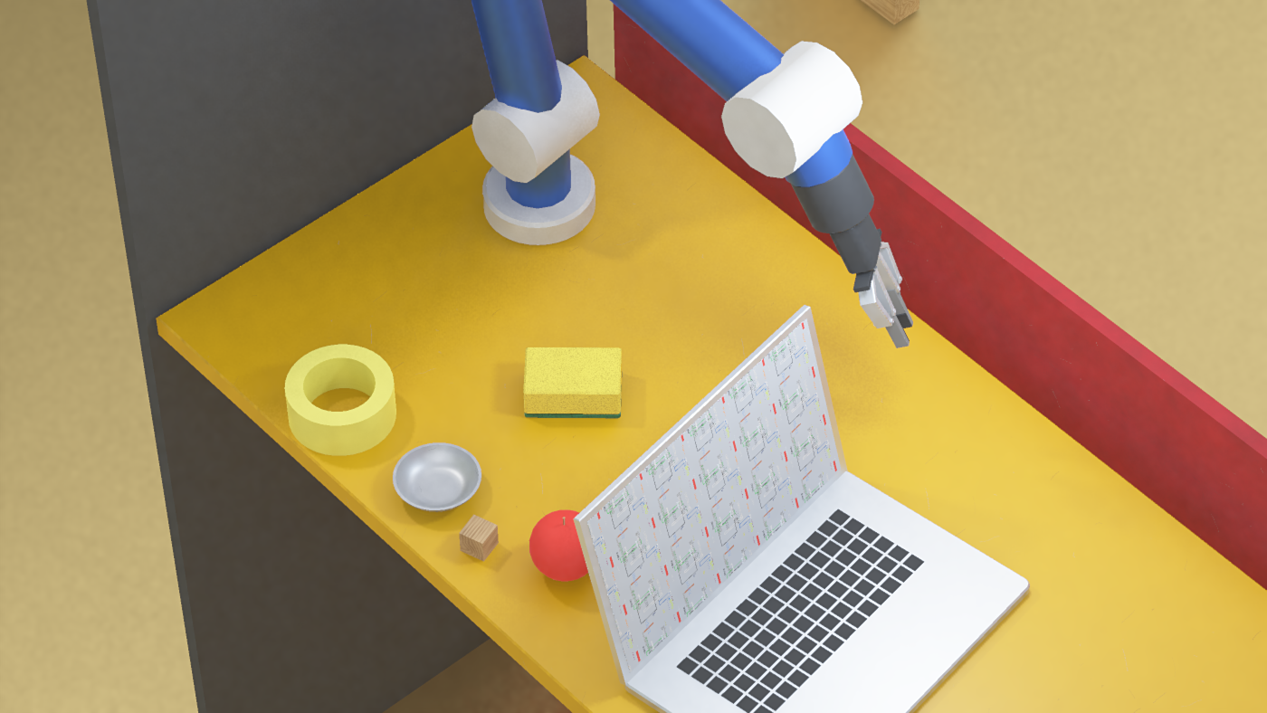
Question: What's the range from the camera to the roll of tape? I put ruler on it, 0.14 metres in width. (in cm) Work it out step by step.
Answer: Real span ≈ 14.0 cm, as given
Endpoints: (287, 406), (393, 394)
Span in the image = sqrt((393 - 287)^2 + (406 - 394)^2) = 107 px
Focal length ≈ 4000 px
Depth = focal length * real span / span in the image = 4000 * 14.0 / 107 = 523.4 cm
